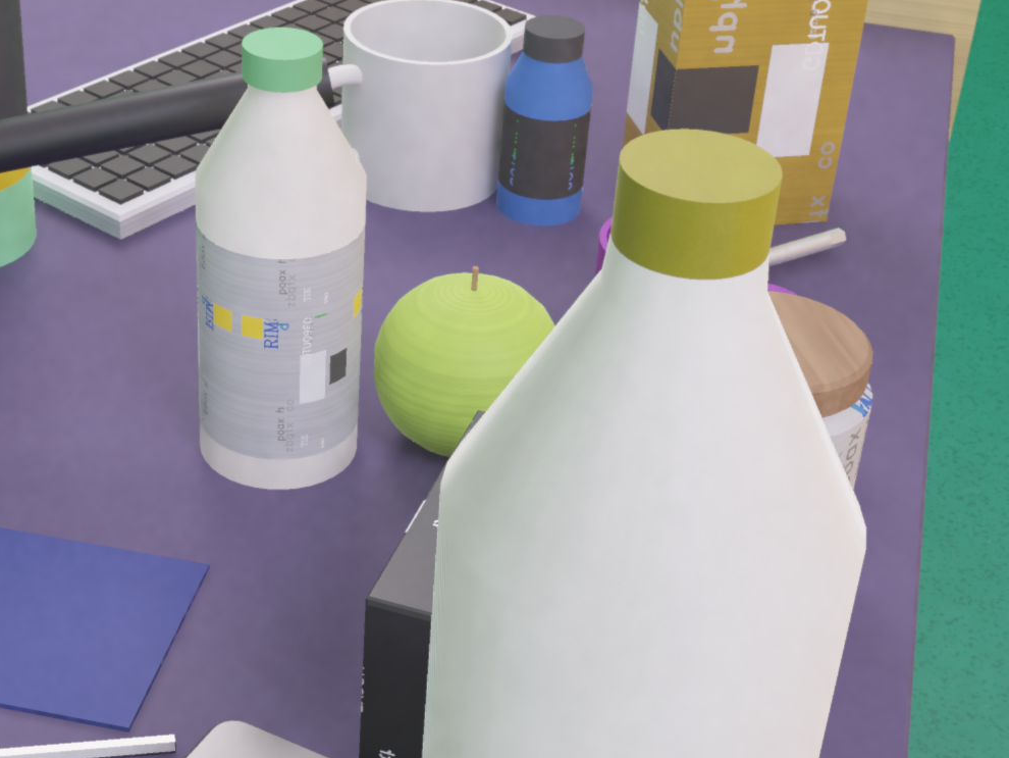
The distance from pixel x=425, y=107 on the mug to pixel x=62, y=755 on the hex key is 43 centimetres.
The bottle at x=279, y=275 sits 73 centimetres from the camera.
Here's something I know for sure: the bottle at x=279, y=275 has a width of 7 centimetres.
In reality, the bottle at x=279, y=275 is 7 centimetres wide.
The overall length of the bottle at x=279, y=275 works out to 20 centimetres.
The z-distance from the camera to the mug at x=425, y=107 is 104 centimetres.
